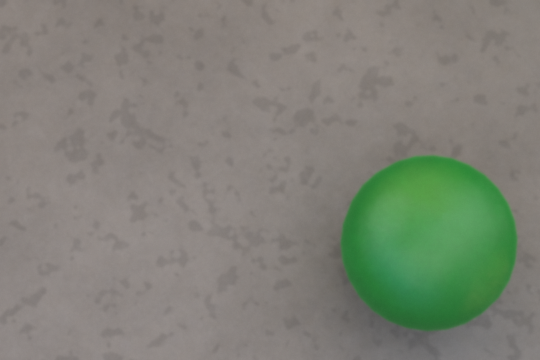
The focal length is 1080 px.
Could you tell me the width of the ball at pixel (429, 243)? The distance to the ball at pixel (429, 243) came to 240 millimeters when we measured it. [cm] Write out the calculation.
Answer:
Depth = 24.0 cm (your figure)
Opposite edges: (367, 181), (490, 304)
Size in the image = sqrt((490 - 367)^2 + (304 - 181)^2) = 174 px
Physical size = depth * size in the image / focal length = 24.0 * 174 / 1080 = 3.9 cm
